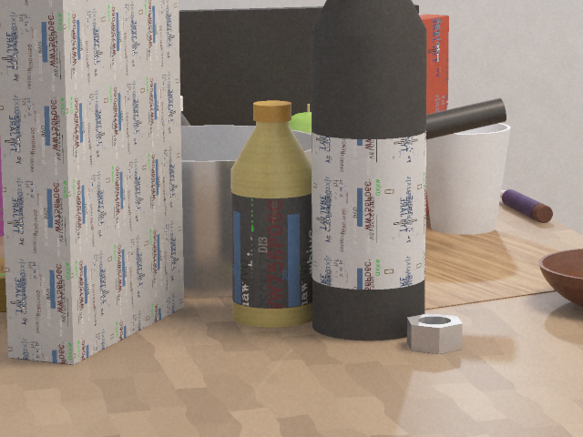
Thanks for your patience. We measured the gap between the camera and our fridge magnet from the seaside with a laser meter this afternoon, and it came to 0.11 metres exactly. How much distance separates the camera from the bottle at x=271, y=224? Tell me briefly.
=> The scene depth at the bottle at x=271, y=224 is 1.48 metres.
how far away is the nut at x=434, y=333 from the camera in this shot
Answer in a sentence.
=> The camera is separated from the nut at x=434, y=333 by 1.42 metres.
